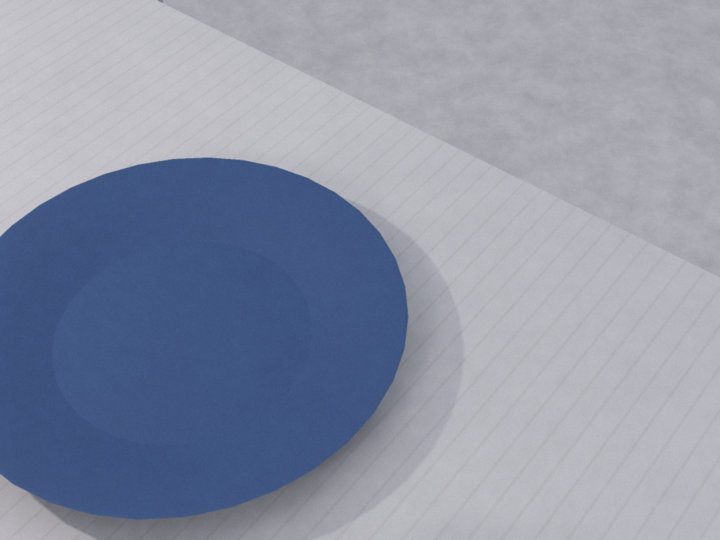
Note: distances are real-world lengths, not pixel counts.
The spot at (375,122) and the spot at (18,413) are 31.2cm apart.
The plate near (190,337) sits 59.1cm from the camera.
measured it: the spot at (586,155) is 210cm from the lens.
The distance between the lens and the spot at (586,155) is 210cm.
